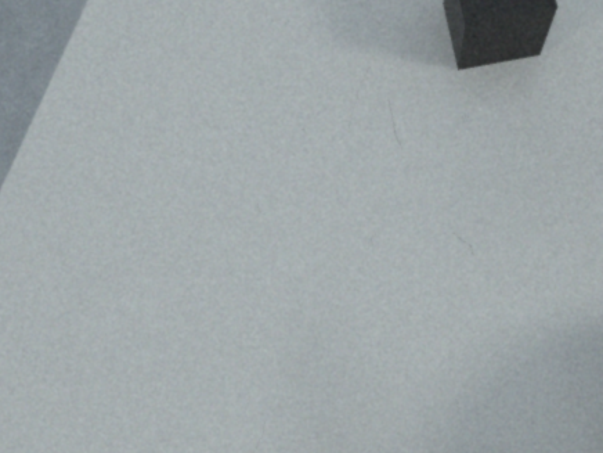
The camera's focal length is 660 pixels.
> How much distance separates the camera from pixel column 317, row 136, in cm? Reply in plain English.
I'd estimate 22.2 cm.
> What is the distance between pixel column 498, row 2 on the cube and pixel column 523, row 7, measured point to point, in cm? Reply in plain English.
The distance is about 0.7 cm.
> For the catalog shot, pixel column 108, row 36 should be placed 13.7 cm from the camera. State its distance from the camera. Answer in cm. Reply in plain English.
About 24.6 cm from the camera.
